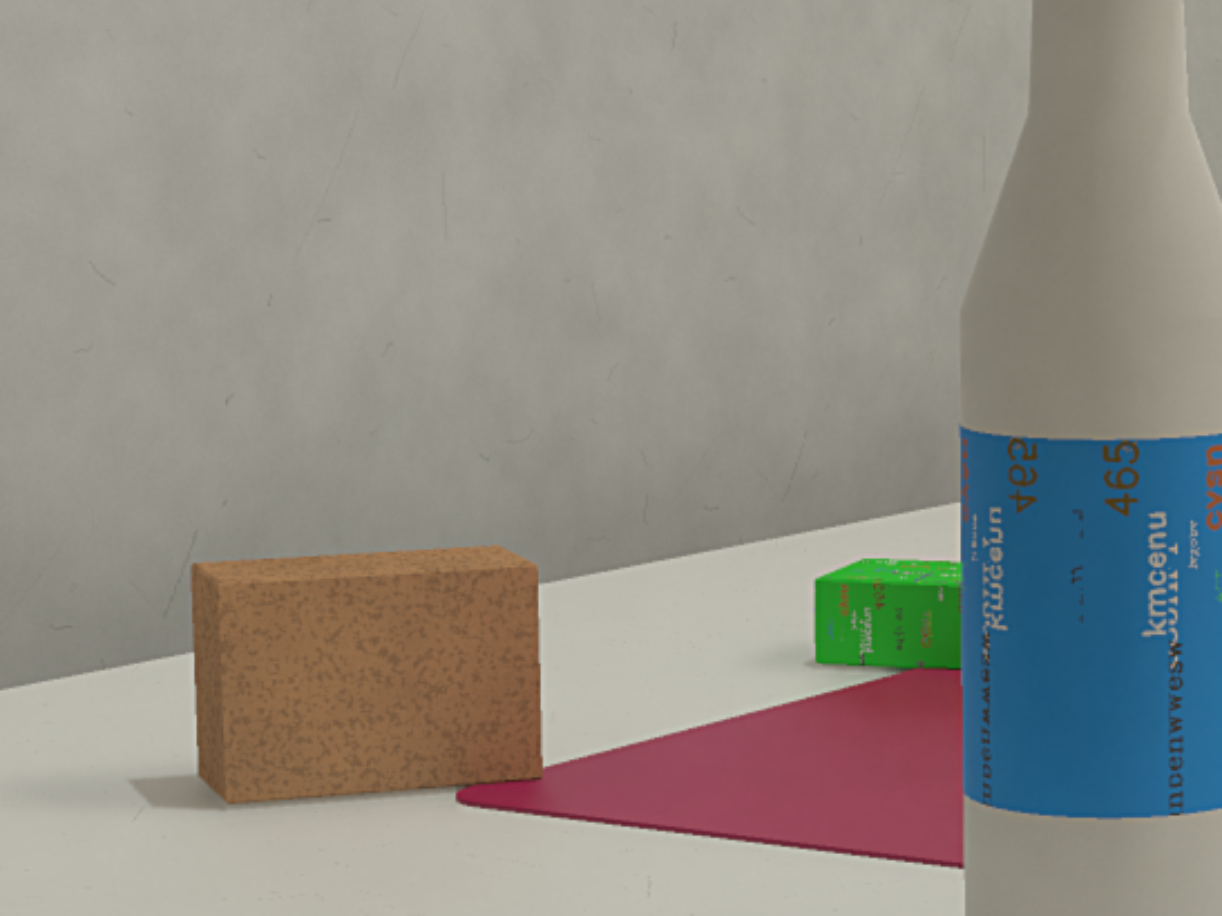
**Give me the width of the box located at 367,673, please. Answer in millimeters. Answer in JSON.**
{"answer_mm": 59}

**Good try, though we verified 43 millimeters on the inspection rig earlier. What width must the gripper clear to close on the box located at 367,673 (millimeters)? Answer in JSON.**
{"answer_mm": 43}

